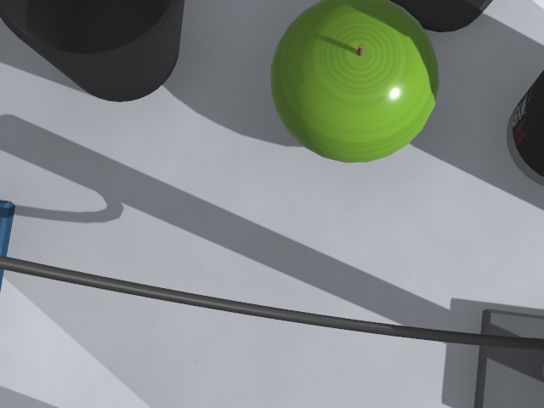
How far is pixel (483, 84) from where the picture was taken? Estimated at 0.579m.
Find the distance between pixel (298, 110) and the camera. 0.515m, roughly.
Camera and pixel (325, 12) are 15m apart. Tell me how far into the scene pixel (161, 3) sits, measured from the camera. Somewhere near 0.575m.
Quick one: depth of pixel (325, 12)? It looks closer to 0.515m, so I'd double-check that 15m.
